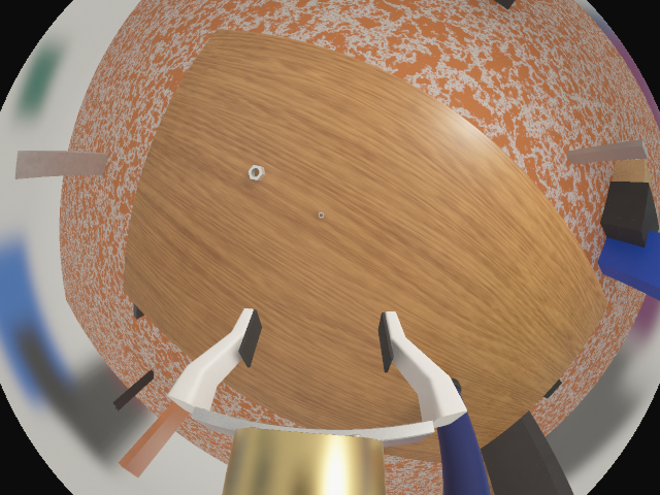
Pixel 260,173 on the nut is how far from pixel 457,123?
36.6 cm.

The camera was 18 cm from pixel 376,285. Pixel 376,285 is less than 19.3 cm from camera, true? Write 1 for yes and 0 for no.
1

